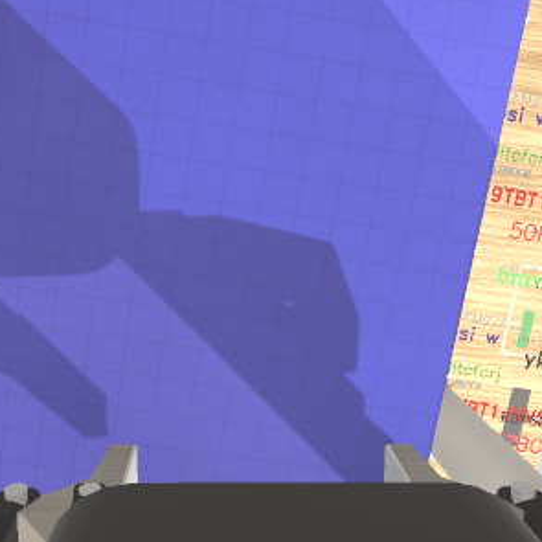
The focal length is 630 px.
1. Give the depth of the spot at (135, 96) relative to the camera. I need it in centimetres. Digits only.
14.8
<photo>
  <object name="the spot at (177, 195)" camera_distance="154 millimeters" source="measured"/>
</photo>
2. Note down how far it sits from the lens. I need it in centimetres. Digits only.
15.4
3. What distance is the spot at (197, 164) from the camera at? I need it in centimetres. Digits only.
15.3
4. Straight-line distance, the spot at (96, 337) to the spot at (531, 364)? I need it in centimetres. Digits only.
100.4
